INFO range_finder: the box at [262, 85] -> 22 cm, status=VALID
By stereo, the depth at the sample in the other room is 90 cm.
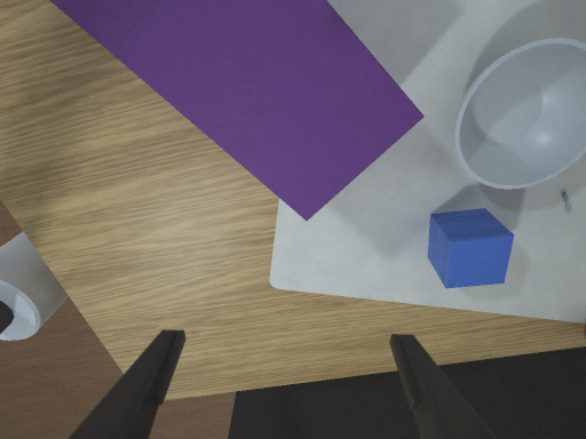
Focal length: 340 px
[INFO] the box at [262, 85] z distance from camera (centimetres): 22
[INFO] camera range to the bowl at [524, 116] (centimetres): 31
